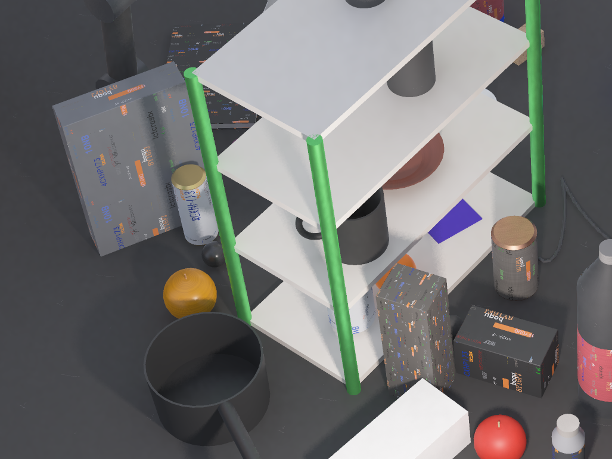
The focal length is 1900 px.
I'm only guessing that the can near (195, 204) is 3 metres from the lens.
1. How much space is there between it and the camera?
2.87 metres
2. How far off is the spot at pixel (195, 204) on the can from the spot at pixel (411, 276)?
0.45 metres
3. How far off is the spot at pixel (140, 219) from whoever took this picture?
2.93 metres
